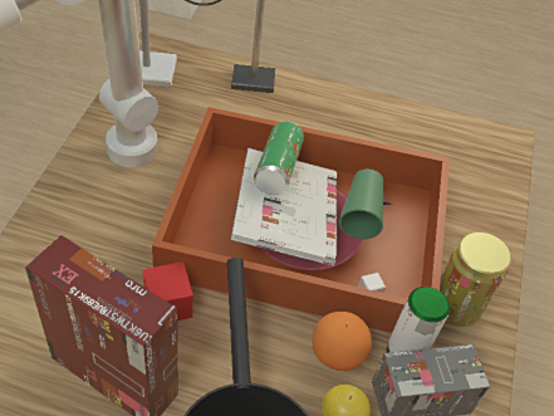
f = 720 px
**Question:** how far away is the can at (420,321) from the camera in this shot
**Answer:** 899 mm

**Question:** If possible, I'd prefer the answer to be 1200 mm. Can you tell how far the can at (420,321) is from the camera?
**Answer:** 899 mm

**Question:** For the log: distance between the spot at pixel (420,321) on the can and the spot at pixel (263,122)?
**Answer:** 442 mm

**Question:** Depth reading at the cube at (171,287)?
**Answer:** 972 mm

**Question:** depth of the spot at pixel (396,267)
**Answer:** 1104 mm

